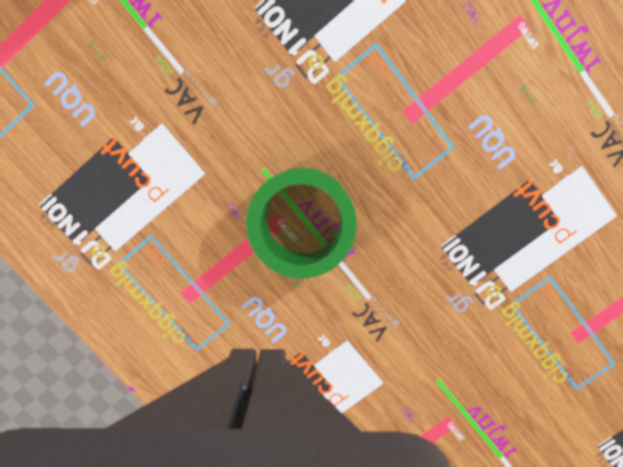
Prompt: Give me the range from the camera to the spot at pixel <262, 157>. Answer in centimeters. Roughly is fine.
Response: 43 cm.

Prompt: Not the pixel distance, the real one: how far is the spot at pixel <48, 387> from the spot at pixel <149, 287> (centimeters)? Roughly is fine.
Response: They're about 126 cm apart.

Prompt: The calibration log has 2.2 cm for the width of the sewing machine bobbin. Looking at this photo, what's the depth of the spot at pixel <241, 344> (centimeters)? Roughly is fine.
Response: 47 cm from the camera.

